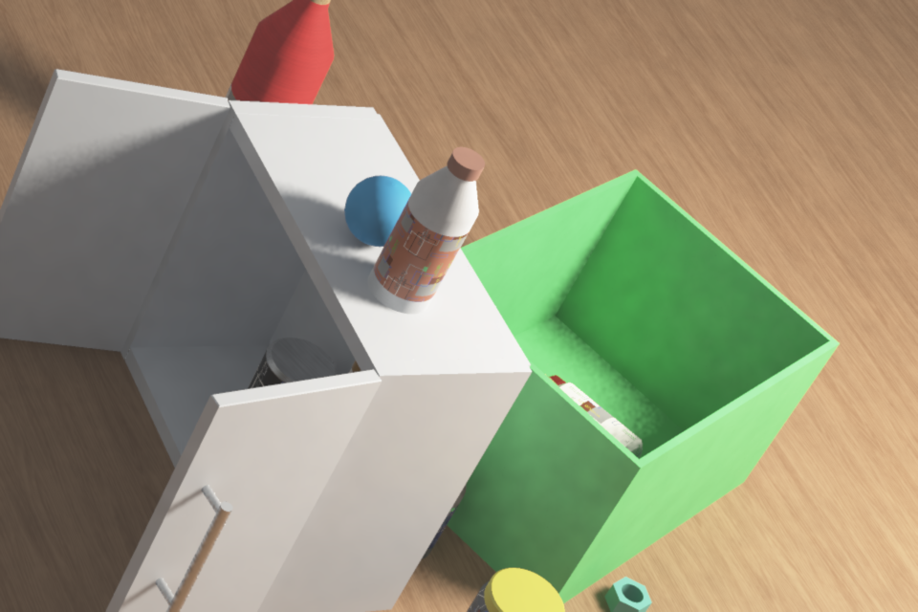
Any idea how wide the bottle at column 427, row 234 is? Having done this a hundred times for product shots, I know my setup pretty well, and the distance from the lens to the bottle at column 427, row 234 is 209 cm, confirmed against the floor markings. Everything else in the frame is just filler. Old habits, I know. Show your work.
Depth ≈ 209.0 cm (your figure)
Edges: (401, 213), (461, 245)
Size in the image = √((461 - 401)² + (245 - 213)²) = 68 px
Focal length ≈ 2410 px
Real size = depth × size in the image / focal length = 209.0 × 68 / 2410 = 5.9 cm
